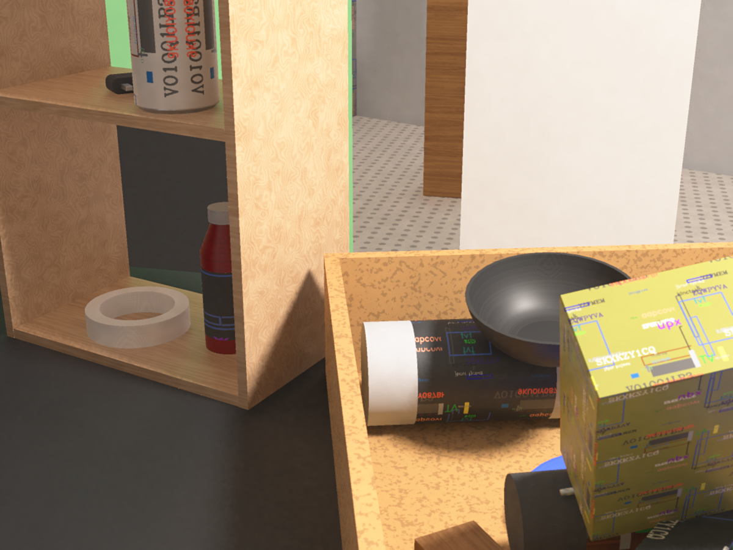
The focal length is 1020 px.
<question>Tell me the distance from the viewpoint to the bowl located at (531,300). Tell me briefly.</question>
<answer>86.8 cm or so.</answer>
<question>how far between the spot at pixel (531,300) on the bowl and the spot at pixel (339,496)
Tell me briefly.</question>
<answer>Approximately 24.8 cm.</answer>
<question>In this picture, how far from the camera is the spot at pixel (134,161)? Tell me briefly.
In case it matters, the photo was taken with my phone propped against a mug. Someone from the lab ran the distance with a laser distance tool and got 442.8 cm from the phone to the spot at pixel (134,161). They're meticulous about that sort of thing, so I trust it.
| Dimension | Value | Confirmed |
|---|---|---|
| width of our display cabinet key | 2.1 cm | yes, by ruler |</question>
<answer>That's 442.8 cm.</answer>
